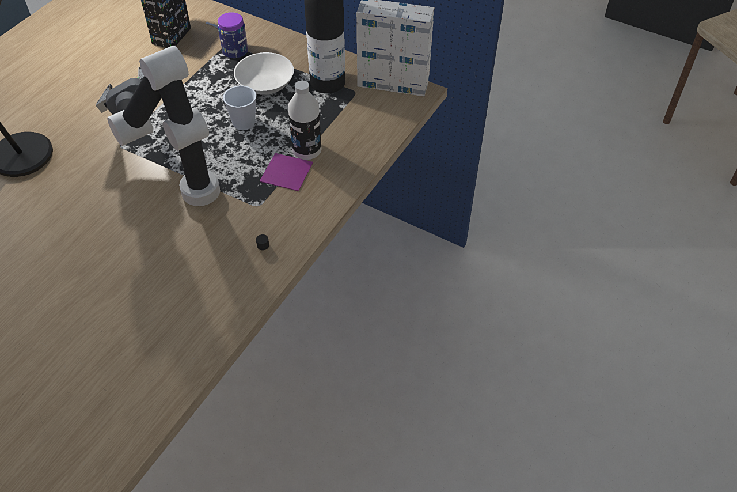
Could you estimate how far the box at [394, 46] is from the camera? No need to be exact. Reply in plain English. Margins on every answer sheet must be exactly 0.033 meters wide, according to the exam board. Roughly 1.8 meters from the viewpoint.
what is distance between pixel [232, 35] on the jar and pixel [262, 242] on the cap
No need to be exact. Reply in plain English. It's about 0.6 meters.
